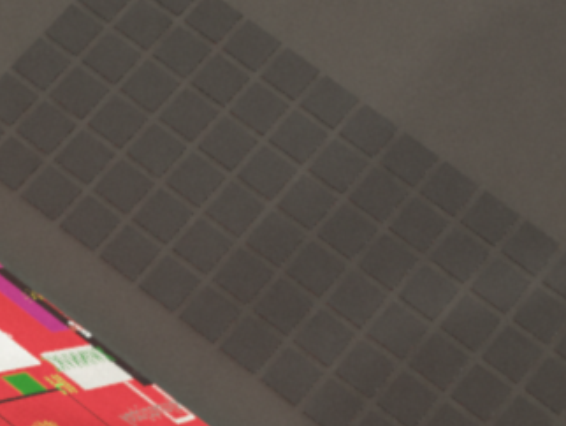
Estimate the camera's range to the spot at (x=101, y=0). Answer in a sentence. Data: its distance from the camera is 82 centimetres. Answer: The scene depth at the spot at (x=101, y=0) is 82 centimetres.
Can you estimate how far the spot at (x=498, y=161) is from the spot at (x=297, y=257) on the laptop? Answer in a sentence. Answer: The segment joining the spot at (x=297, y=257) on the laptop and the spot at (x=498, y=161) has a length of 8.5 centimetres.
